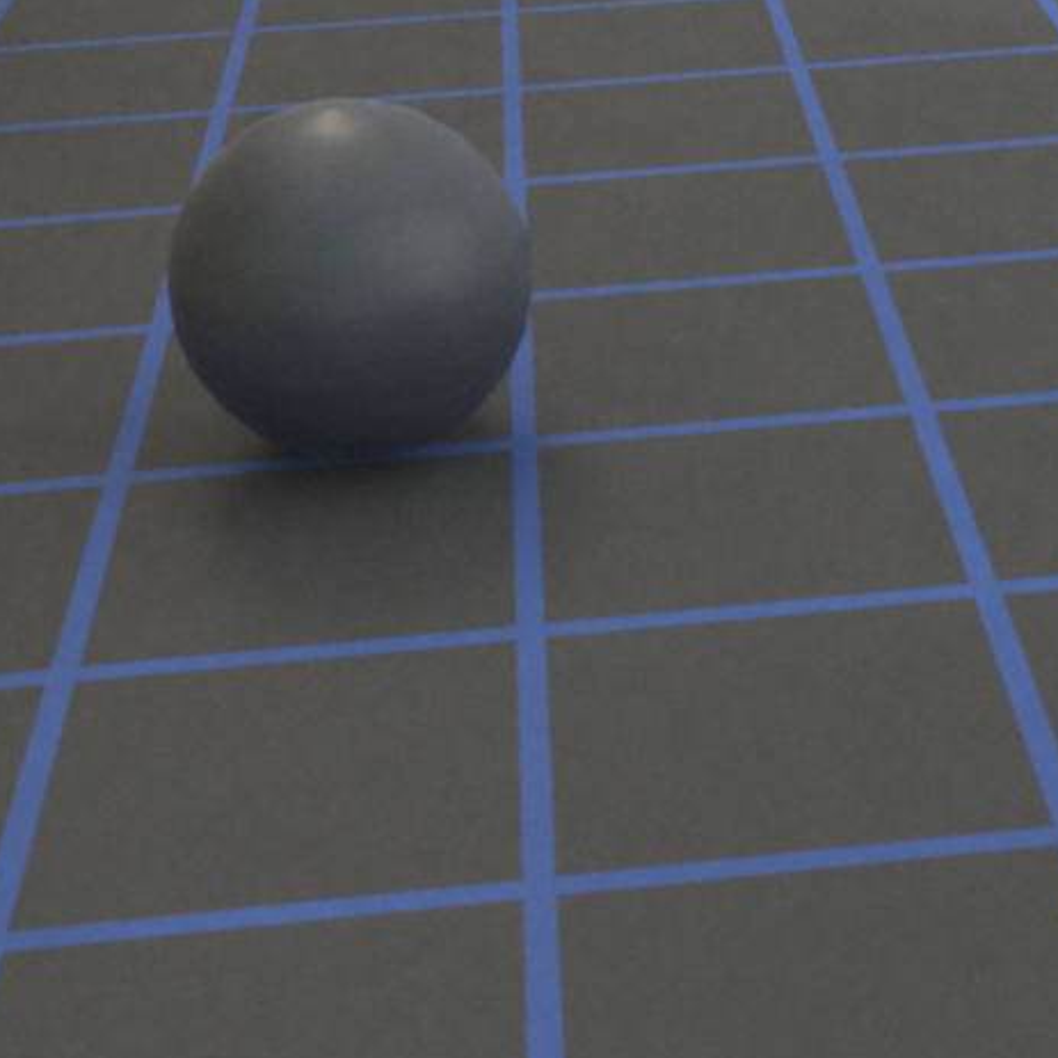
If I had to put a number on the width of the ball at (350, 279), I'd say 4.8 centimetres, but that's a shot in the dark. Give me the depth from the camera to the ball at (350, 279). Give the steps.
Physical size: about 3.8 cm
Edges: (167, 278), (531, 278)
Apparent size = 531 - 167 = 364 px
Focal length: about 2790 px
Depth = focal length * physical size / apparent size = 2790 * 3.8 / 364 = 29.1 cm
